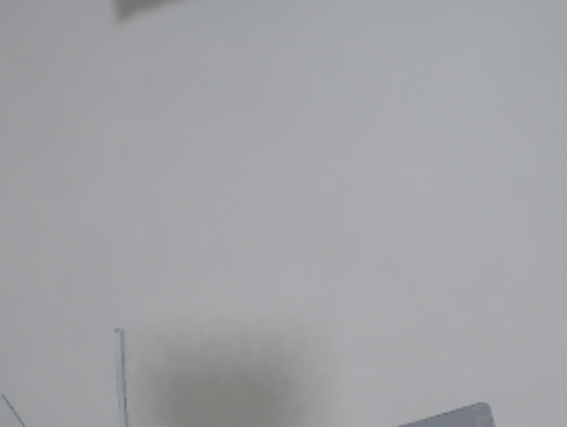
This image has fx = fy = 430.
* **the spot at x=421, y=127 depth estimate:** 11.4 centimeters
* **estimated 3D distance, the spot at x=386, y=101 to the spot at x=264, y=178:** 4 centimeters
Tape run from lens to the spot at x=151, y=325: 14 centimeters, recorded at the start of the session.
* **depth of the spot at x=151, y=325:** 14 centimeters
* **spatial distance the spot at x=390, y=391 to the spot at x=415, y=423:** 1.5 centimeters
